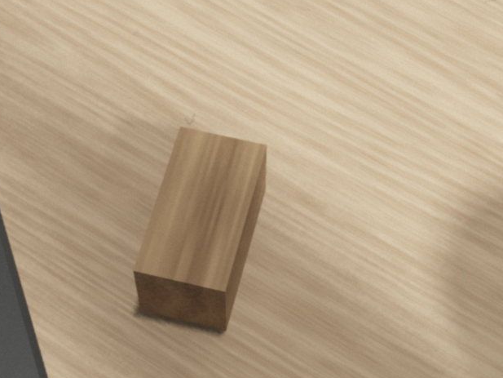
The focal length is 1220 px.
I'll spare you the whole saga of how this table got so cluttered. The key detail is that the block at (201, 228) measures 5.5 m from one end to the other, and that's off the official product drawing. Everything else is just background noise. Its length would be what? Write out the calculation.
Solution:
5.5 m can't be right, so I'll go by the picture.
Depth ≈ 35.5 cm
Edge pixels: (174, 317), (225, 137)
Apparent size = √((225 - 174)² + (317 - 137)²) = 187 px
Physical size = depth · apparent size / focal length = 35.5 · 187 / 1220 = 5.4 cm
